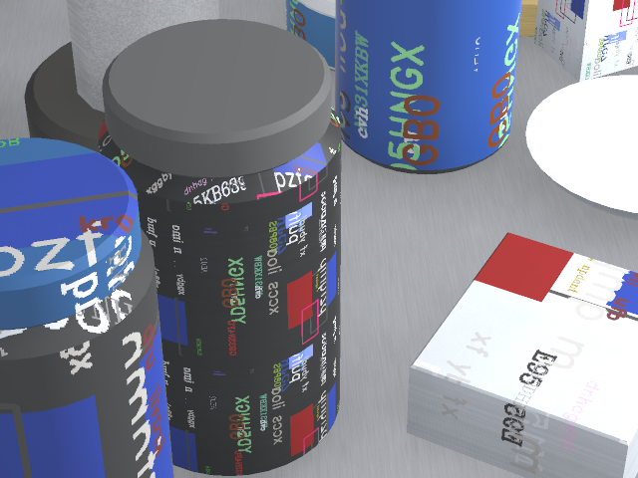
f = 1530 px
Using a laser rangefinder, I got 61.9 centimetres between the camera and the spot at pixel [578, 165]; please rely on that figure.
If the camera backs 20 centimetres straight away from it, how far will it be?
Going by the figure you gave, it's 81.9 centimetres.
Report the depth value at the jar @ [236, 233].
42.4 centimetres from the camera.
